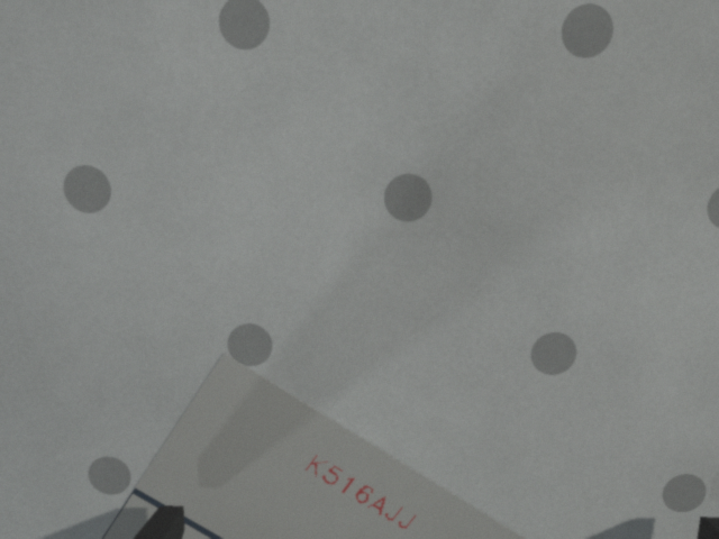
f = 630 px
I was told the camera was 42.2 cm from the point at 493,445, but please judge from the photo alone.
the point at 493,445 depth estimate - 11.7 cm.
